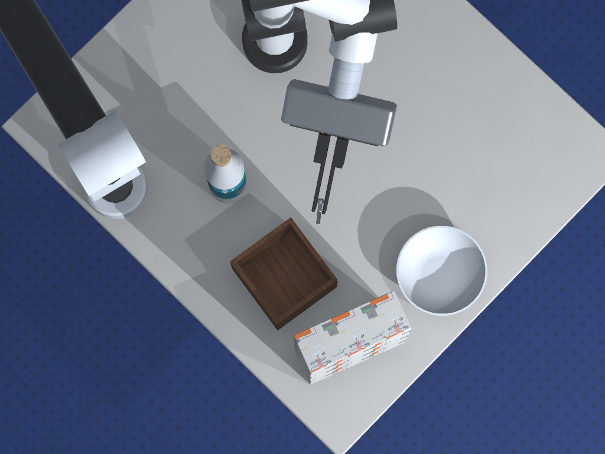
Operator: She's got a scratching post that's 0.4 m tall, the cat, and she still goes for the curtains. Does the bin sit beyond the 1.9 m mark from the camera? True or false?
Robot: True
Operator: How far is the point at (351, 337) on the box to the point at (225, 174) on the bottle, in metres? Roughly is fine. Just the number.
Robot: 0.3
